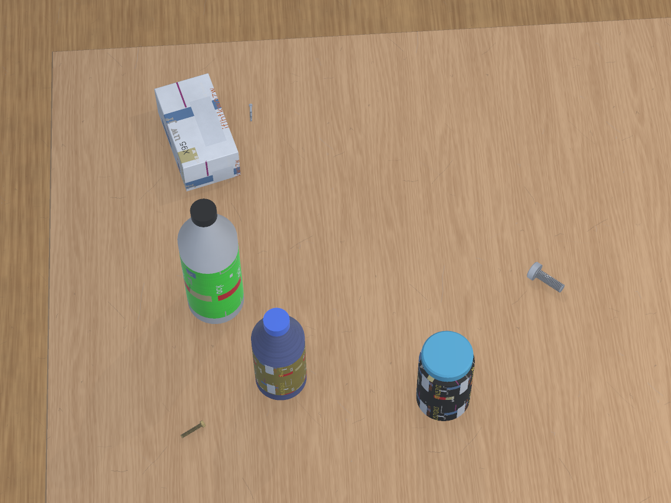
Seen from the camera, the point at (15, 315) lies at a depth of 326 centimeters.
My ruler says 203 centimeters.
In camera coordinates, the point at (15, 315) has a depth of 203 centimeters.
